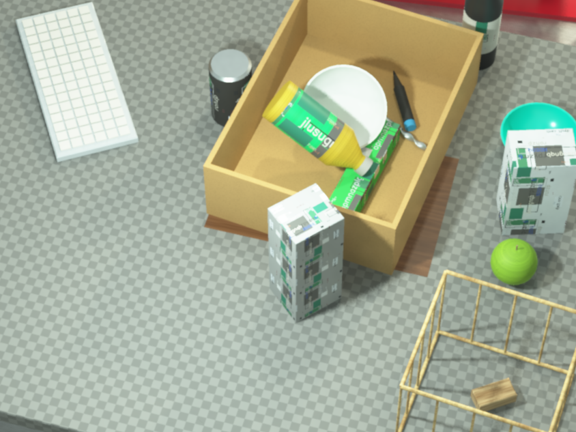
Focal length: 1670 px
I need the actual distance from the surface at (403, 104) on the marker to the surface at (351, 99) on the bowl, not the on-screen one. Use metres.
Estimated: 0.1m.
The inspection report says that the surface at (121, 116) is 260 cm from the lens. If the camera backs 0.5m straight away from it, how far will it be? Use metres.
It works out to 3.1m.
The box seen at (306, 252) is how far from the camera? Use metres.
2.27m from the camera.
